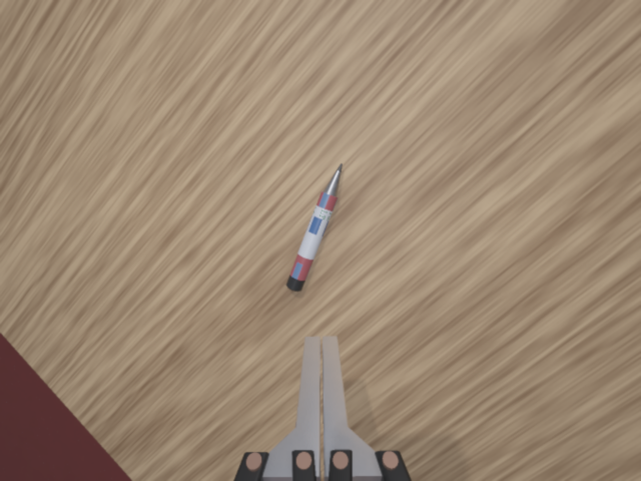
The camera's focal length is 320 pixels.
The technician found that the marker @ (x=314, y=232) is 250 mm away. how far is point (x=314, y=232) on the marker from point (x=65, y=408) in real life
1708 mm
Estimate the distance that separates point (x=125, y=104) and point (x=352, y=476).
324 mm
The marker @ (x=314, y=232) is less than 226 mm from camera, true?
no
